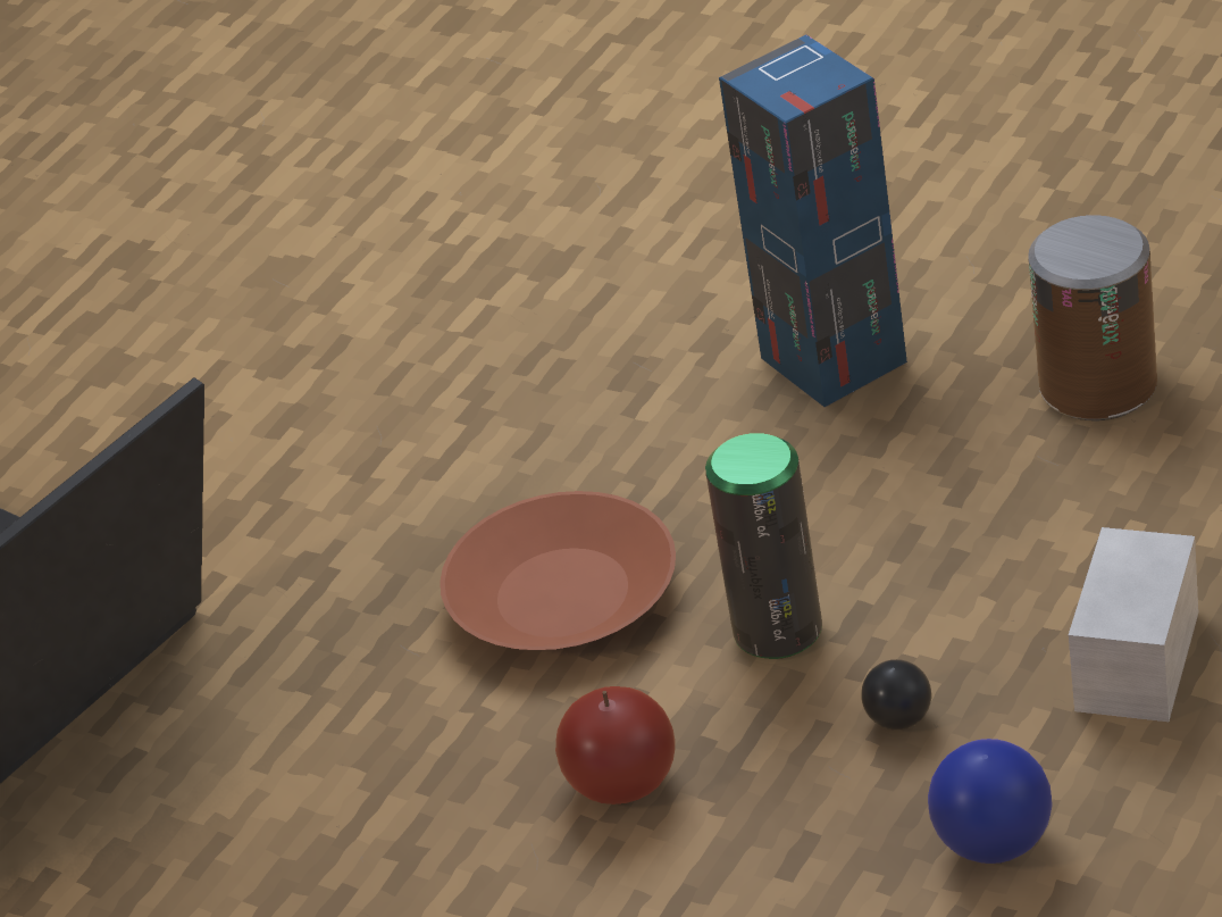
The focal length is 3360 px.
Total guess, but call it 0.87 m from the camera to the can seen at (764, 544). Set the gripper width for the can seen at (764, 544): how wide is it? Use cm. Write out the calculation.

Distance from the camera: about 191.4 cm
Endpoints: (719, 553), (809, 538)
Apparent size = sqrt((809 - 719)^2 + (553 - 538)^2) = 91 px
Physical size = distance from the camera * apparent size / focal length = 191.4 * 91 / 3360 = 5.2 cm
